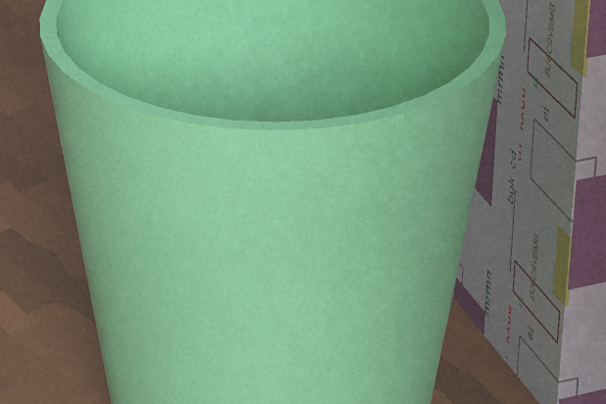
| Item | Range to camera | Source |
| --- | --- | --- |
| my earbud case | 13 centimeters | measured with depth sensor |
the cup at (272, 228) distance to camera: 41 centimeters
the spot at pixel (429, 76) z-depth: 47 centimeters
